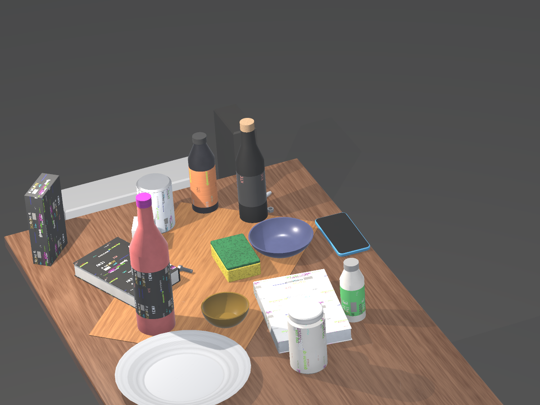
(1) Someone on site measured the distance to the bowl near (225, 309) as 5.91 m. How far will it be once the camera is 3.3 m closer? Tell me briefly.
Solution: That comes to 2.61 m.
